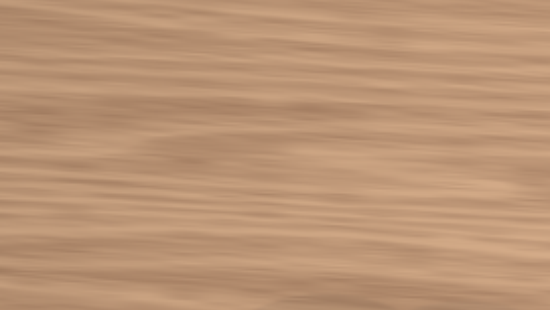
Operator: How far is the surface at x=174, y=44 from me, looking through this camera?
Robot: 19.1 cm
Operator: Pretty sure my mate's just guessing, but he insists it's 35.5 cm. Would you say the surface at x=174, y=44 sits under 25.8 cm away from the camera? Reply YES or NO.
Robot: YES
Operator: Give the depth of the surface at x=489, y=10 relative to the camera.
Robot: 18.8 cm
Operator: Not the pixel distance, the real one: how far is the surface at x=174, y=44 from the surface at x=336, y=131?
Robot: 4.7 cm
